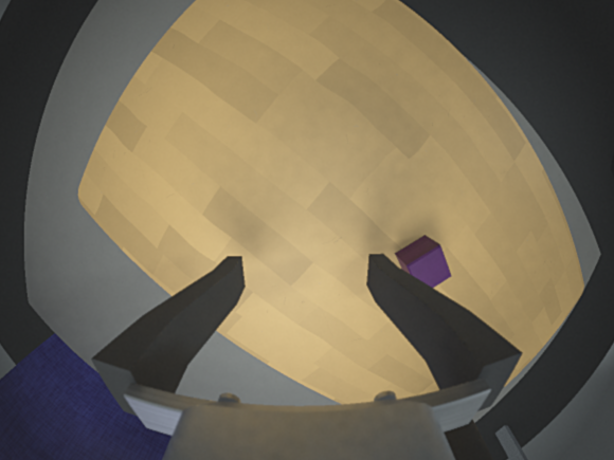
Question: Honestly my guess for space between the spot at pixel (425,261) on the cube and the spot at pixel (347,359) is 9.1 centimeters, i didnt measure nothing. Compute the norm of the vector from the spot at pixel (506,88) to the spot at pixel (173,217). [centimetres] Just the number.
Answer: 134.4

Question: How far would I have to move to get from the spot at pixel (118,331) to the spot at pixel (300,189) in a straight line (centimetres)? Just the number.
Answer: 24.9

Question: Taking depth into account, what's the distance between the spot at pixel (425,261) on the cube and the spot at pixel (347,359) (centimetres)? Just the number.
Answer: 11.5

